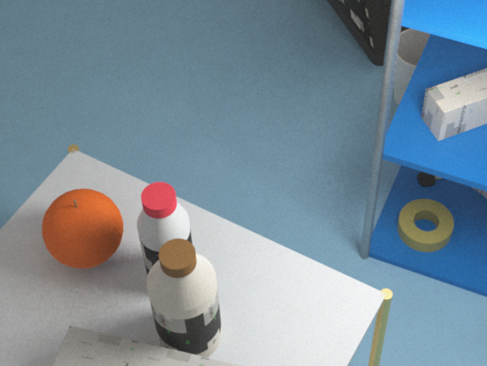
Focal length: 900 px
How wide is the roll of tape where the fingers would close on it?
6.8 cm

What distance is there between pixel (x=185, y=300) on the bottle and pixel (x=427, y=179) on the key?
53.5 cm

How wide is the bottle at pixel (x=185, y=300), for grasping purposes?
5.7 cm

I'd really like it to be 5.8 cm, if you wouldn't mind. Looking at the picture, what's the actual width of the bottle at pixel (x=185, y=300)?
5.7 cm

